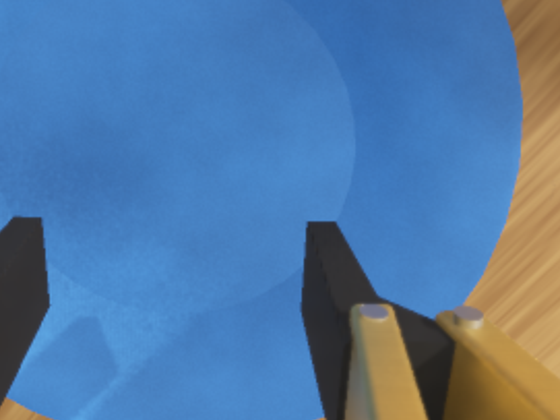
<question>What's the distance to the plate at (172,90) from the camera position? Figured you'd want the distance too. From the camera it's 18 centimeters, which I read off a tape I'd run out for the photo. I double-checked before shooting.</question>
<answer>18 centimeters.</answer>
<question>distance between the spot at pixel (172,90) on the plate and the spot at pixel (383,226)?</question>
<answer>7.6 centimeters</answer>
